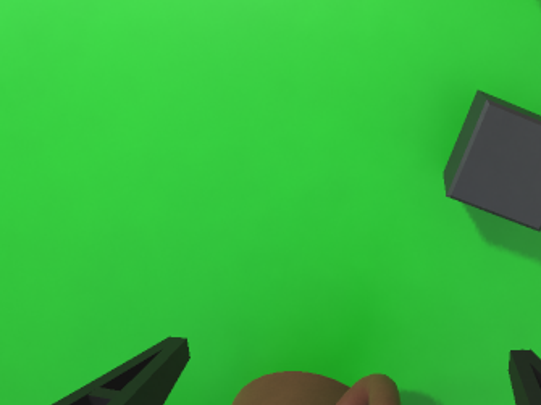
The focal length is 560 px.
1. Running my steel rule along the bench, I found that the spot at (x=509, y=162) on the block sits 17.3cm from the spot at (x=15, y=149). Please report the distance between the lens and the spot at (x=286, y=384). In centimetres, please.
18.9cm.
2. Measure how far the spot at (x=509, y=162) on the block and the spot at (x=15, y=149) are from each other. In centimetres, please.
I get 17.3cm.
